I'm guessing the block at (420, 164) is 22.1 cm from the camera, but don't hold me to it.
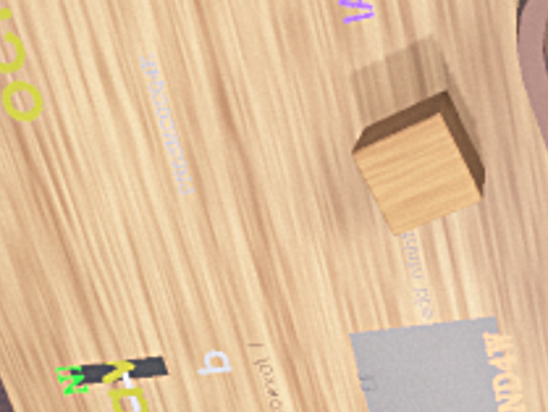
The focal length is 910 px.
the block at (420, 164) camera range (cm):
22.2
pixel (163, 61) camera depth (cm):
25.5
